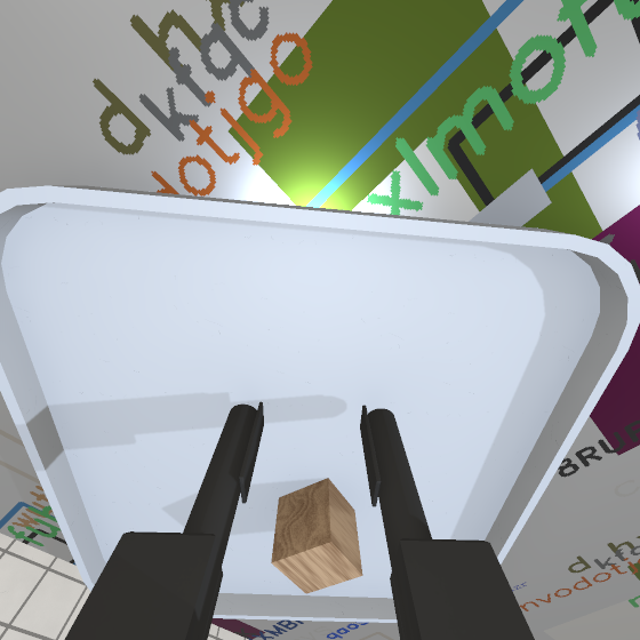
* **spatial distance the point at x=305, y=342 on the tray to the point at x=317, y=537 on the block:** 84 millimeters
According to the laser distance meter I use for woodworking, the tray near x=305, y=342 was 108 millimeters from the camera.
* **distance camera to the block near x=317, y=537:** 117 millimeters
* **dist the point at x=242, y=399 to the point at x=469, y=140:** 115 millimeters
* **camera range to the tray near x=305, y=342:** 108 millimeters
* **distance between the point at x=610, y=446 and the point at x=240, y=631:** 252 millimeters
